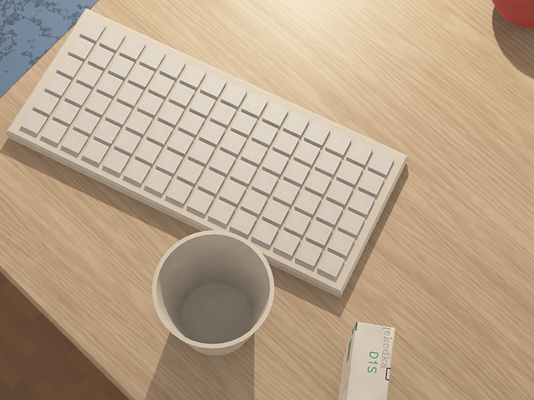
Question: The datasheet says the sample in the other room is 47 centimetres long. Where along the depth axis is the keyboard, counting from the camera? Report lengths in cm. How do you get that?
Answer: Physical size ~ 30.0 cm
Edge pixels: (46, 68), (374, 227)
Size in the image = sqrt((374 - 46)**2 + (227 - 68)**2) = 365 px
Focal length ~ 1030 px
Distance = focal length * physical size / size in the image = 1030 * 30.0 / 365 = 84.7 cm
